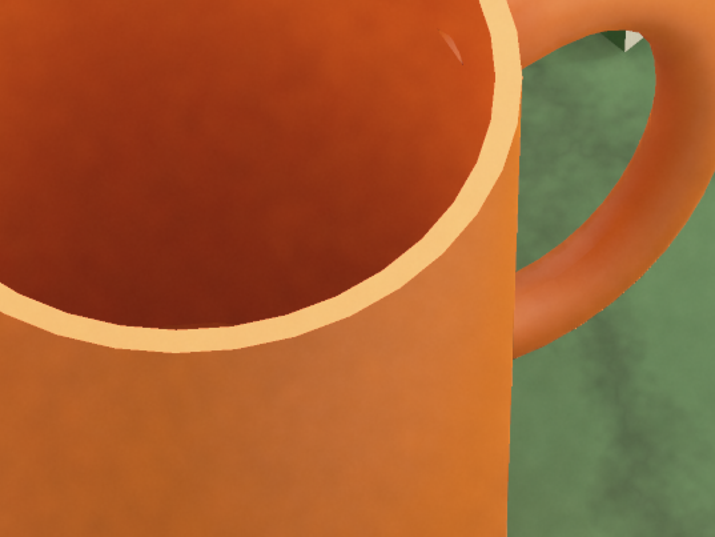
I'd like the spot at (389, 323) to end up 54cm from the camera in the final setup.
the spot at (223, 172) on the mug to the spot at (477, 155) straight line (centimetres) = 5.5
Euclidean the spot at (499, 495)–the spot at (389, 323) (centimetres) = 7.1
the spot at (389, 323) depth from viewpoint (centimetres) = 60.1
